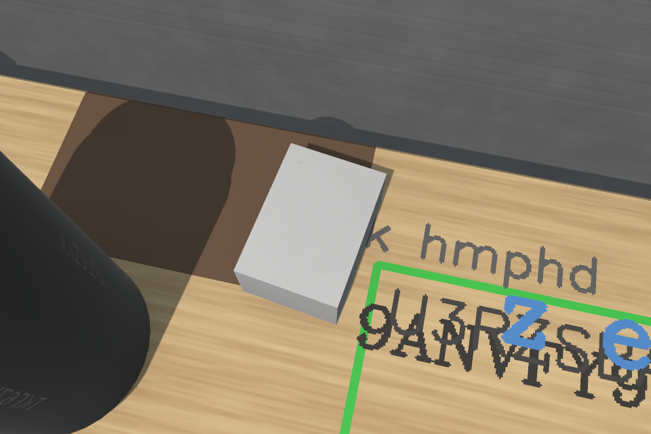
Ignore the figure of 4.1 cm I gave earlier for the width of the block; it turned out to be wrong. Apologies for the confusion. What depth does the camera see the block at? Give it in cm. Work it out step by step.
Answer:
Actual size ~ 4.2 cm
Edges: (259, 212), (363, 250)
Apparent size = sqrt((363 - 259)**2 + (250 - 212)**2) = 111 px
Focal length ~ 590 px
Depth = focal length * actual size / apparent size = 590 * 4.2 / 111 = 22.3 cm
